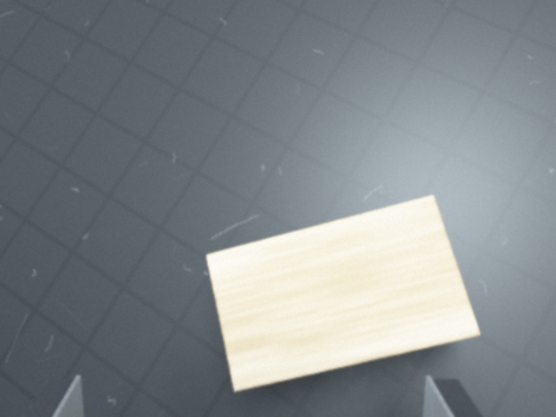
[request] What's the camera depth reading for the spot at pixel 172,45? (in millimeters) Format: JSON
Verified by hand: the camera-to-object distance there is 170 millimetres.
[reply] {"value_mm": 170}
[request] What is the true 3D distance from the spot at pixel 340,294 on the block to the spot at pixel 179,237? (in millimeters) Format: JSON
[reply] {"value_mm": 57}
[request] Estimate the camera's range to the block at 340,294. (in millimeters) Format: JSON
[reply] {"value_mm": 119}
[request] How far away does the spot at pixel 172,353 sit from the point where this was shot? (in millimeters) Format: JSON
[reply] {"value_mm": 149}
